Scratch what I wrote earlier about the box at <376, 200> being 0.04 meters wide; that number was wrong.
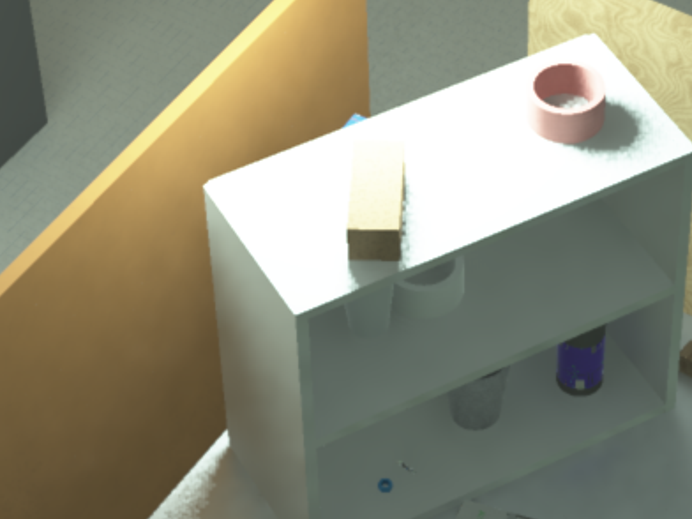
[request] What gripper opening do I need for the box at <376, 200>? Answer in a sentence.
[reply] It's about 0.06 meters across.
